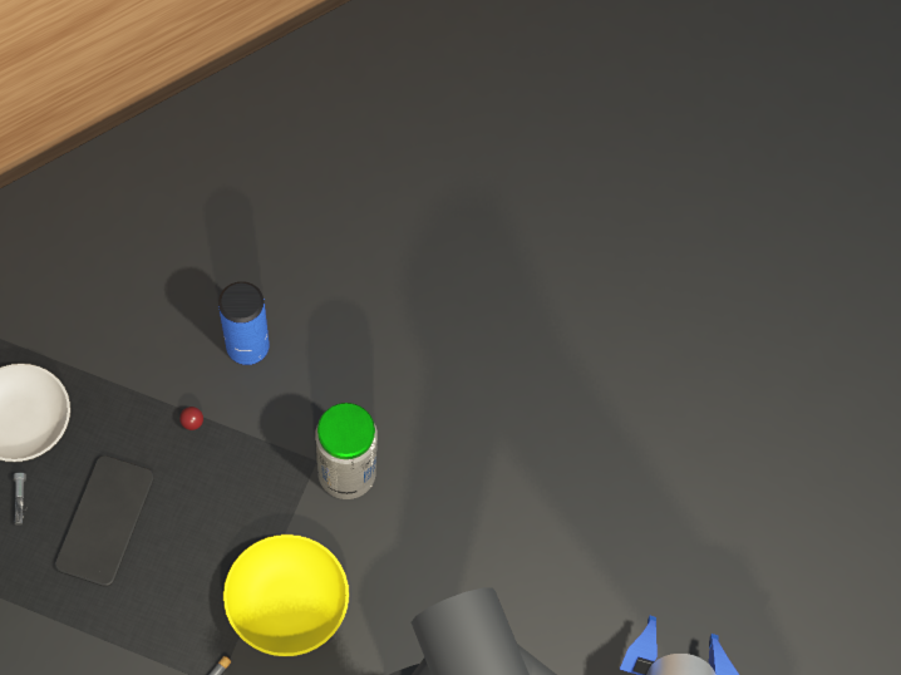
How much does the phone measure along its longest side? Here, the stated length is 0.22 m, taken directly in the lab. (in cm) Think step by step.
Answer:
Physical span = 22.0 cm (given)
So the length is 22.0 cm.
